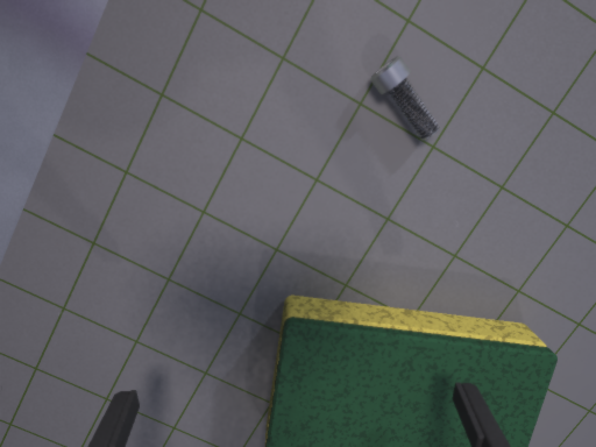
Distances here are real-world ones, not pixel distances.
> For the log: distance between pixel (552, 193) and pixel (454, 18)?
Roughly 7.7 cm.
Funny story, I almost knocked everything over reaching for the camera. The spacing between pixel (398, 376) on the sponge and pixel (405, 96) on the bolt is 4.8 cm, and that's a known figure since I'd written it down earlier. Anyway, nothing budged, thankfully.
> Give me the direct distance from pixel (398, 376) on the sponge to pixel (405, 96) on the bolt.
4.8 cm.
